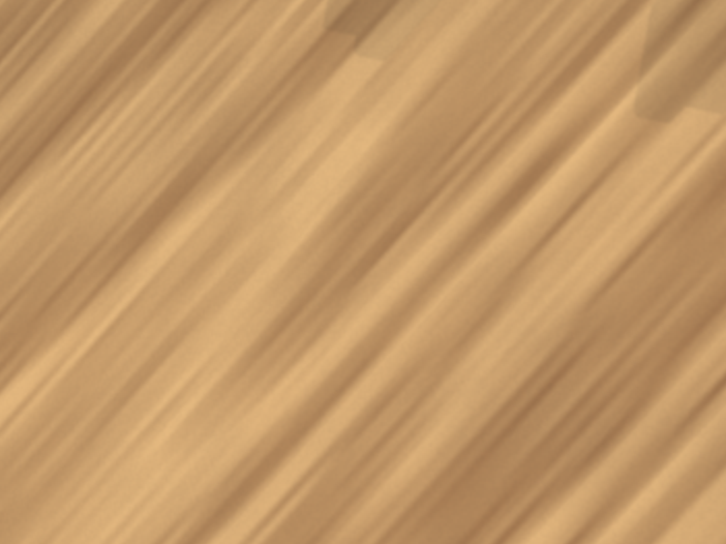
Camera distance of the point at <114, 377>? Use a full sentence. The camera is separated from the point at <114, 377> by 7 inches.
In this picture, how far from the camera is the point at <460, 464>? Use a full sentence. Measured from the camera, the point at <460, 464> is 6.4 inches away.
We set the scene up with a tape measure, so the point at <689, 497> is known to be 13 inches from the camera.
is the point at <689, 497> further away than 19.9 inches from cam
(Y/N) N
